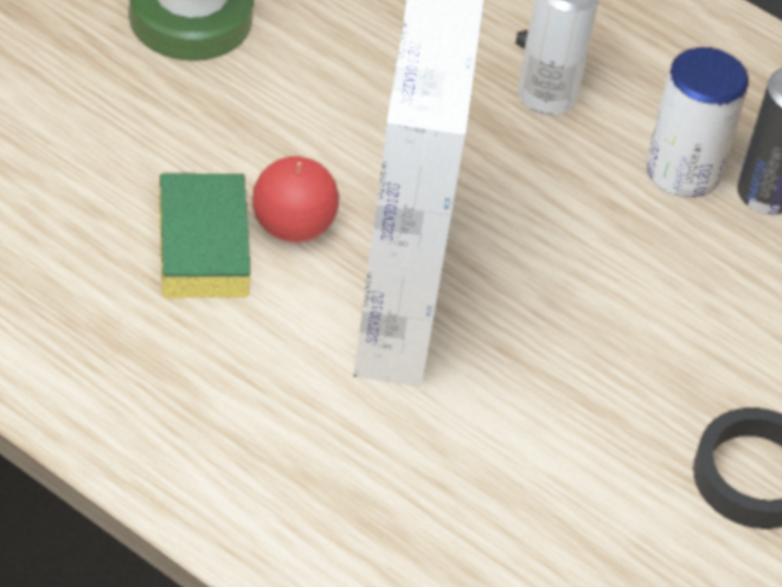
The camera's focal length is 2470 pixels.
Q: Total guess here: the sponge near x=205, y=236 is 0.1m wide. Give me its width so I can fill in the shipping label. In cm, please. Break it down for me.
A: Depth ≈ 198.3 cm
Edge pixels: (160, 235), (248, 235)
Size in the image = 248 - 160 = 88 px
Actual size = depth * size in the image / focal length = 198.3 * 88 / 2470 = 7.1 cm
